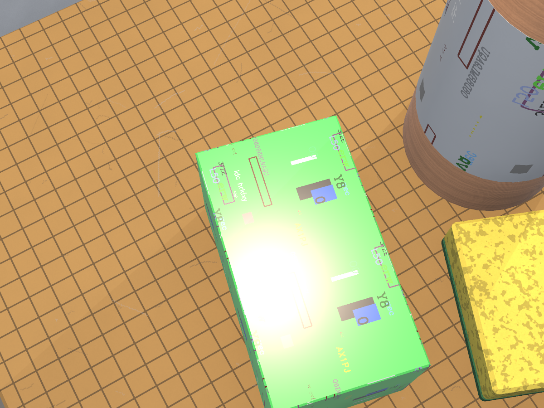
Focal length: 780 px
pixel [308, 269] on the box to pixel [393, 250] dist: 9 centimeters
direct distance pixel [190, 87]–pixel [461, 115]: 17 centimeters
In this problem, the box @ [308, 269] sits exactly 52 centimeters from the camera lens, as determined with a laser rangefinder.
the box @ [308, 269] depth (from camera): 52 centimeters
